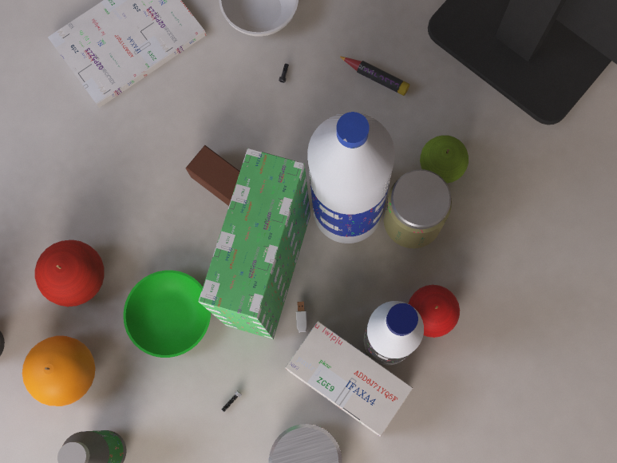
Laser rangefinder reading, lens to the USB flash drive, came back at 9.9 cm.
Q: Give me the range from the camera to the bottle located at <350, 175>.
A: ~81.6 cm
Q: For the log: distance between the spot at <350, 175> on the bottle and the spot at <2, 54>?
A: ~57.9 cm
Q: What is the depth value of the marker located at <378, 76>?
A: ~109.5 cm
